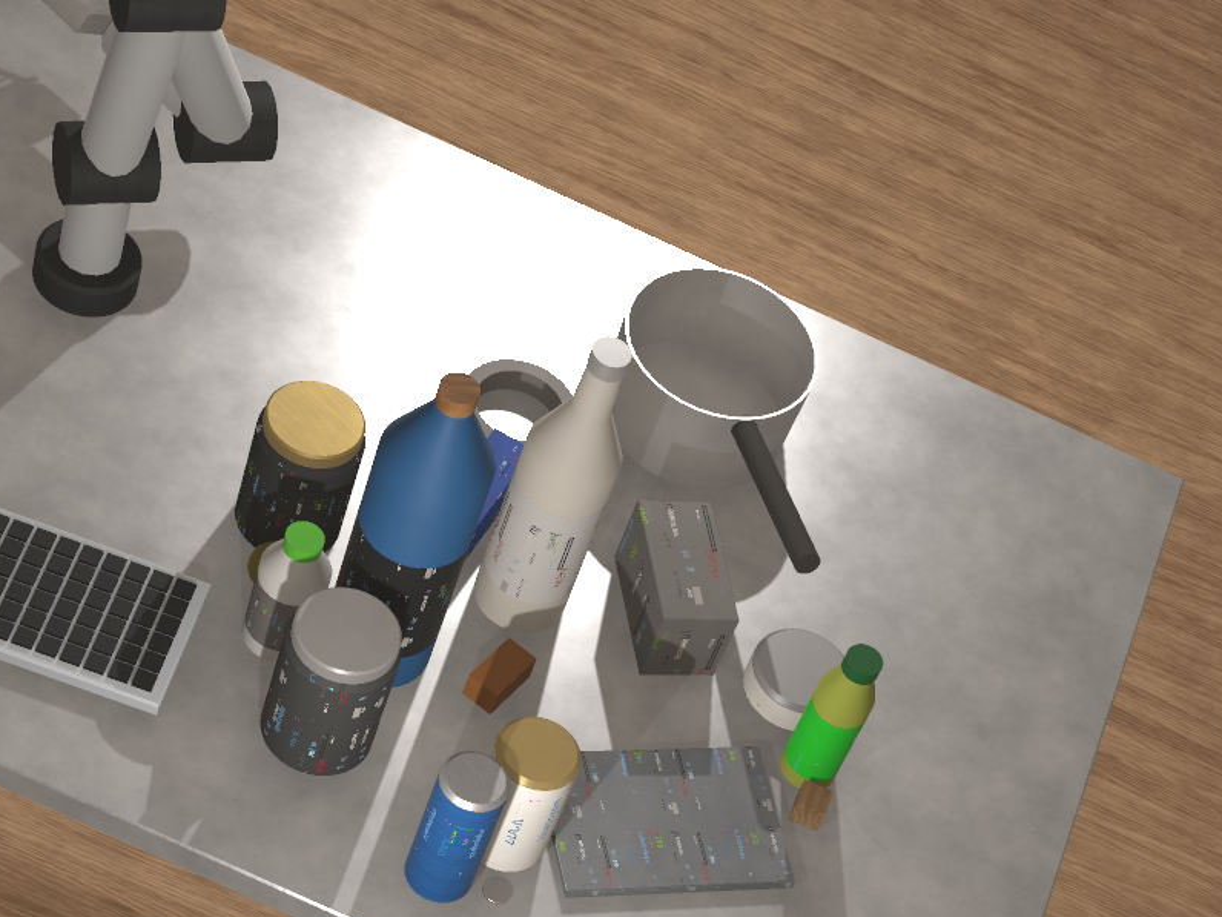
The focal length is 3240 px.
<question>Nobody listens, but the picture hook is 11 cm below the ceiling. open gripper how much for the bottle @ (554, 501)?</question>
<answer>7 cm</answer>
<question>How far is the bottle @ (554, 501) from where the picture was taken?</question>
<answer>Somewhere near 248 cm.</answer>
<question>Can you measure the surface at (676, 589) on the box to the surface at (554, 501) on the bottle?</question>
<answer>Just about 15 cm.</answer>
